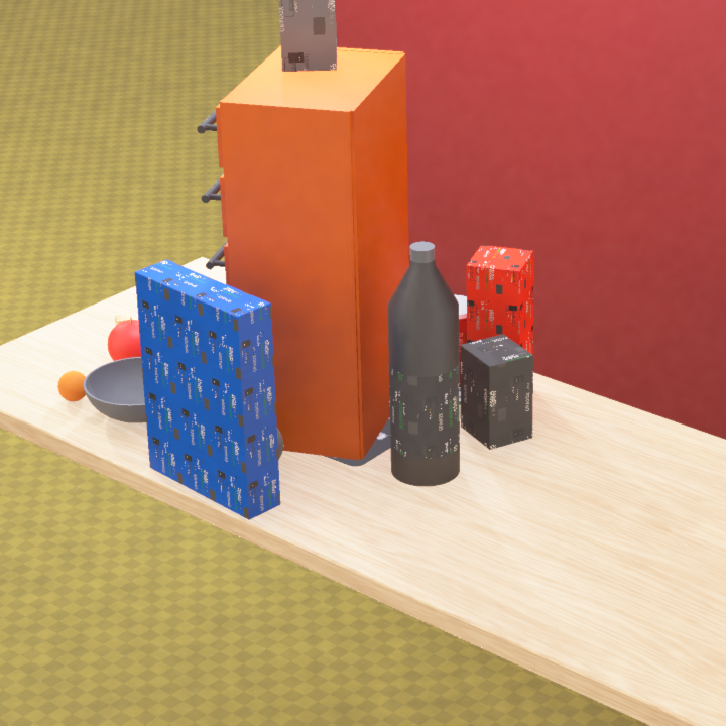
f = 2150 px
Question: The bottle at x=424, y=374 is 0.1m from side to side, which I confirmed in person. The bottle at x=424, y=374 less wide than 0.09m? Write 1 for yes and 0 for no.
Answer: 0

